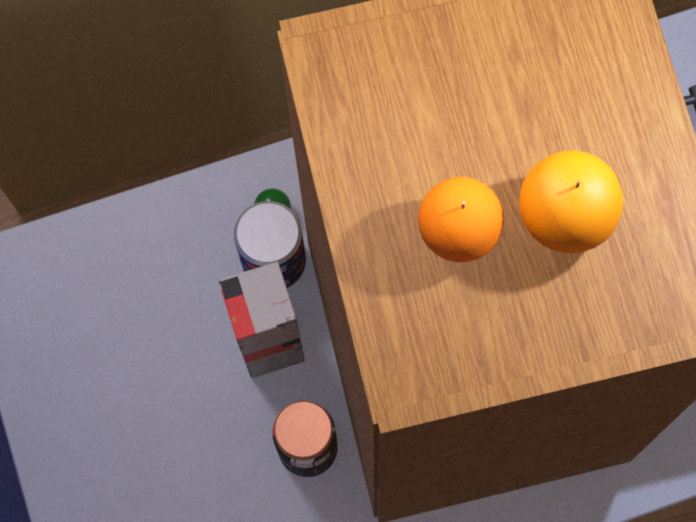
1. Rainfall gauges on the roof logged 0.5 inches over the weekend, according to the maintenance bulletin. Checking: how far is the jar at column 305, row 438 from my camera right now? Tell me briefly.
Looks like 61.4 inches.
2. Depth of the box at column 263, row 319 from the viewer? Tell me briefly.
Somewhere near 60 inches.
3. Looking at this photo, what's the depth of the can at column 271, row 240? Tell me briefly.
Depth: 64.2 inches.
